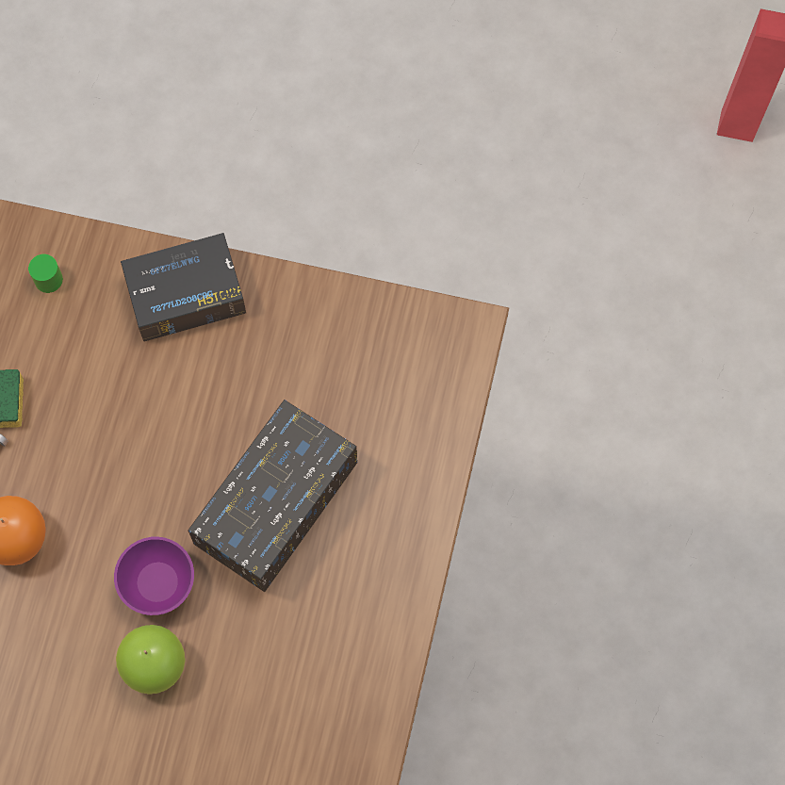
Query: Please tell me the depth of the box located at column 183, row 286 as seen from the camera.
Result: 6 ft
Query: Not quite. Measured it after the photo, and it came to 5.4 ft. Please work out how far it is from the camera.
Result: 5.4 ft
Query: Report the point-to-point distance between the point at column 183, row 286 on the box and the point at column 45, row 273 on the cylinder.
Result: 0.5 ft
